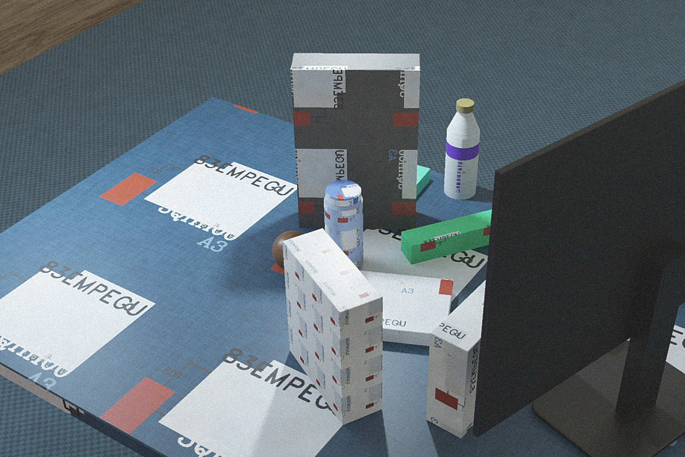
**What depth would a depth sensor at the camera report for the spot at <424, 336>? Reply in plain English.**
Close to 1.49 m.

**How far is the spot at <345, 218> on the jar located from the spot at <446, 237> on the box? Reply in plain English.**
~0.19 m

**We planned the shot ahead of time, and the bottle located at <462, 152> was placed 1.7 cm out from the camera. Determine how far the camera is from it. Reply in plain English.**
1.7 cm can't be right. It looks like about 1.74 m.

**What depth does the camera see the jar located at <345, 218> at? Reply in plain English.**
About 1.56 m from the camera.

